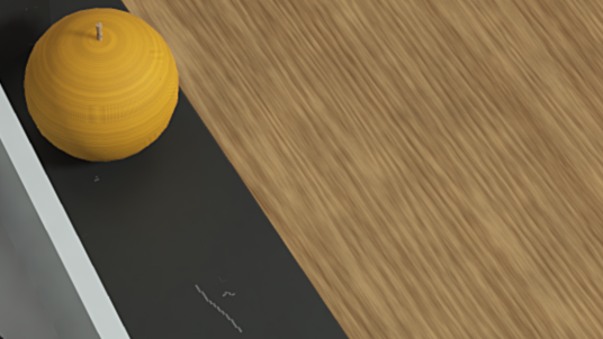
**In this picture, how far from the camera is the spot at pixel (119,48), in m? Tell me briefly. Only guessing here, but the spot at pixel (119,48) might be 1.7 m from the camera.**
Roughly 1.44 m from the viewpoint.

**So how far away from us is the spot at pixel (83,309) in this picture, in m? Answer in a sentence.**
It's roughly 1.34 m from the lens.

